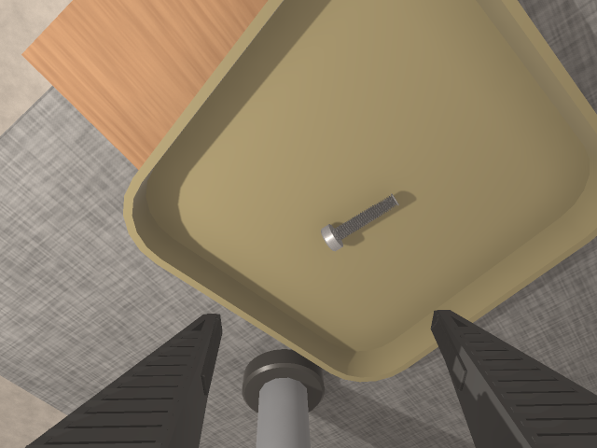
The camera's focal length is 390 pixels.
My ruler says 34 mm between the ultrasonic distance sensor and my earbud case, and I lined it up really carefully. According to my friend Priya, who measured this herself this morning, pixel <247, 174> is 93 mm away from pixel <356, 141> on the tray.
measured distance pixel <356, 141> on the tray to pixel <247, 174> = 93 mm
